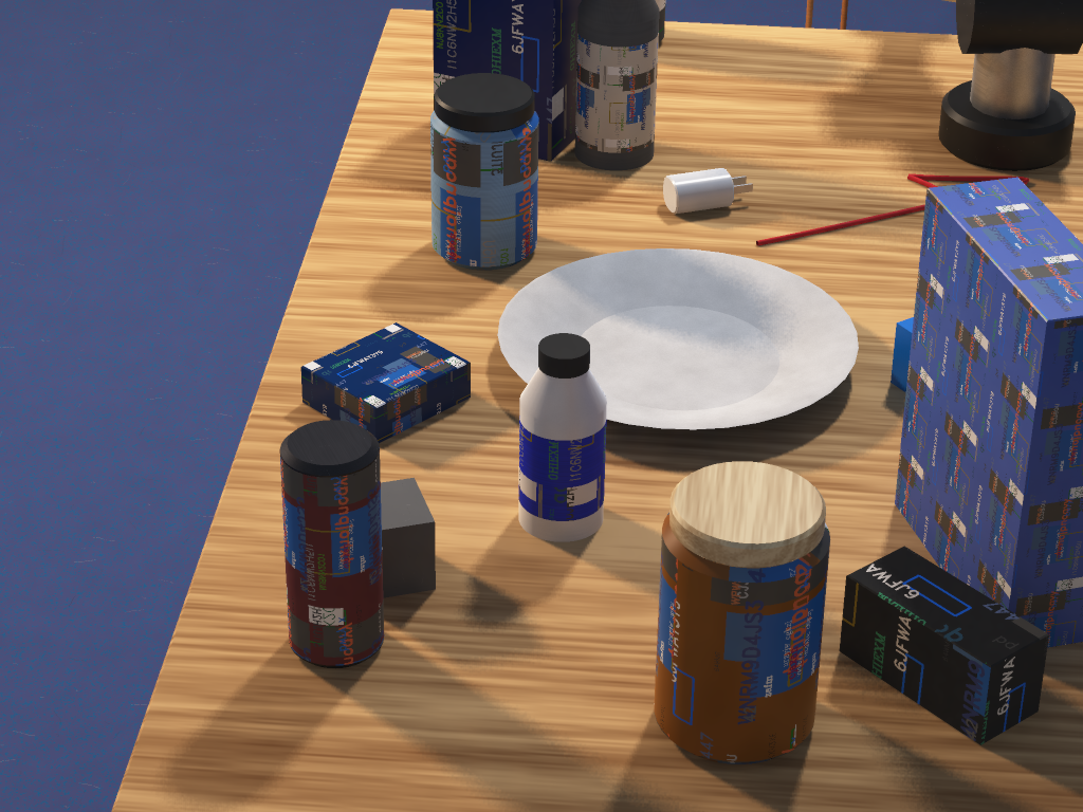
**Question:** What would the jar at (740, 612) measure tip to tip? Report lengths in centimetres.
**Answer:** around 16 centimetres

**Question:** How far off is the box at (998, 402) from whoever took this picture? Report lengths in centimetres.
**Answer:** around 140 centimetres

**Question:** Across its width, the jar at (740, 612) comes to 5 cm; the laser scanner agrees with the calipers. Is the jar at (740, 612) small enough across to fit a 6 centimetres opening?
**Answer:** yes

